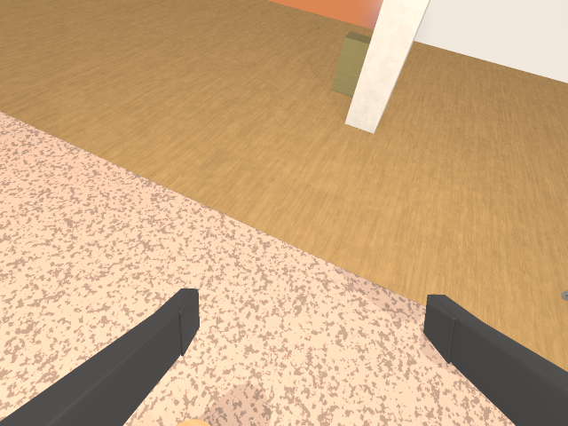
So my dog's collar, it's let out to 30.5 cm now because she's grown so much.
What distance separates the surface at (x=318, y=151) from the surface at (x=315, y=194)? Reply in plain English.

The direct distance between the surface at (x=318, y=151) and the surface at (x=315, y=194) works out to 41.9 cm.

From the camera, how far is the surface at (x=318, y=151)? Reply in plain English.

Along the camera's viewing axis, the surface at (x=318, y=151) is 193.1 cm out.

